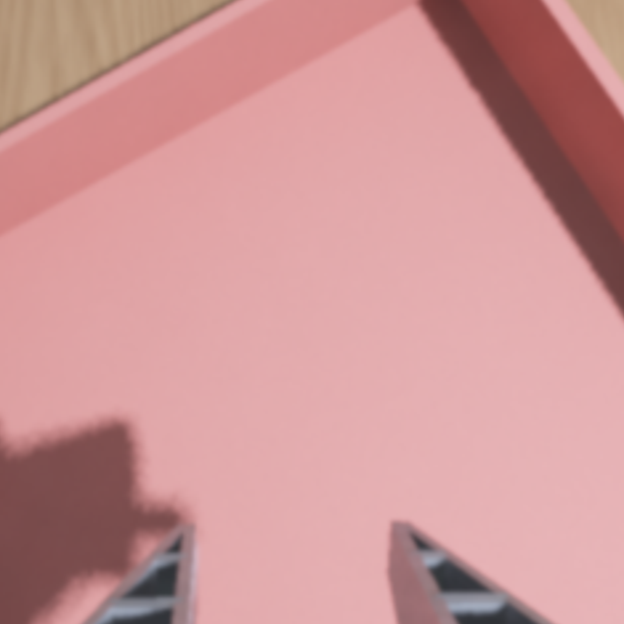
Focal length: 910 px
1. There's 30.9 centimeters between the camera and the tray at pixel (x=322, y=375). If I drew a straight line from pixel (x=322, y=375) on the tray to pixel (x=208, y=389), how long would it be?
3.9 centimeters
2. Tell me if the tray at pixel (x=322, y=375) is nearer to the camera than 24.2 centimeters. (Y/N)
N
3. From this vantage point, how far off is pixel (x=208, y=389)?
31 centimeters
